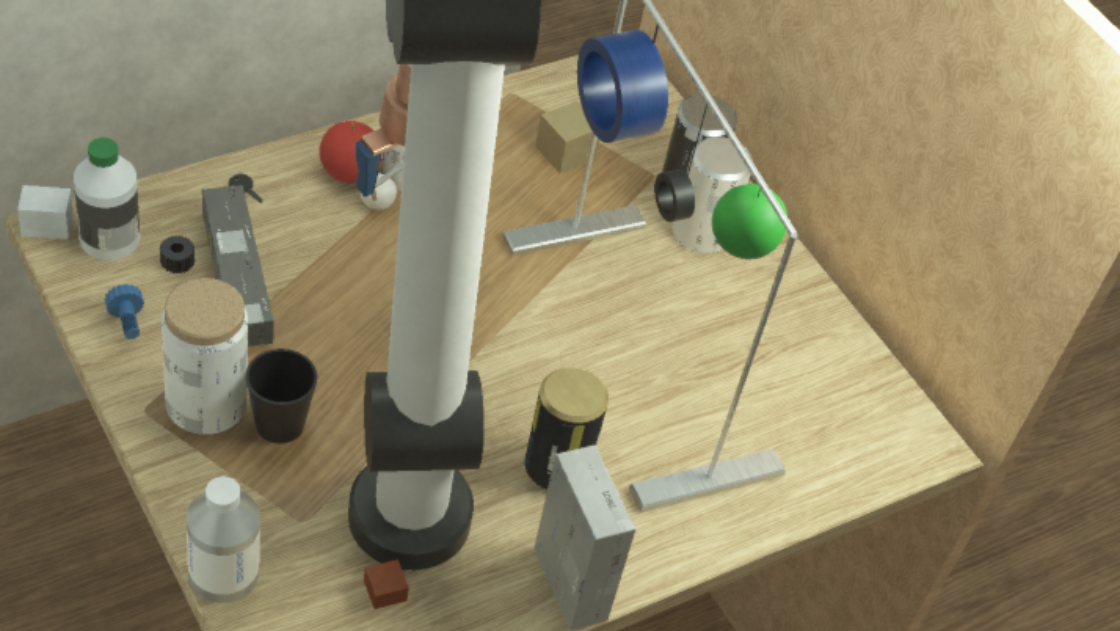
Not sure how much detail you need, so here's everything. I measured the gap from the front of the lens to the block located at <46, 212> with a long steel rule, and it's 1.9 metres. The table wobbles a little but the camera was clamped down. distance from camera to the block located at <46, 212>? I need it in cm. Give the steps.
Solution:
Depth ≈ 190.0 cm (from the question)
Answer: 190.0 cm
